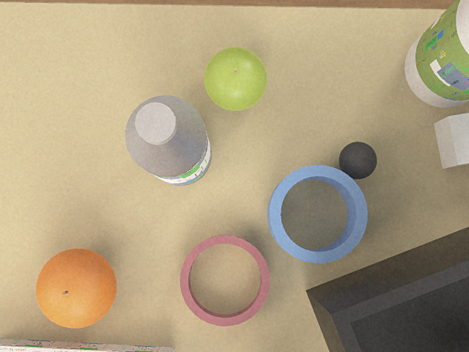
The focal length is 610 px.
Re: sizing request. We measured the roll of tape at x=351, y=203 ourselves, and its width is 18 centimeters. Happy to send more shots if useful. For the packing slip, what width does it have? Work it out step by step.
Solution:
True size = 18.0 cm, as given
Answer: 18.0 cm
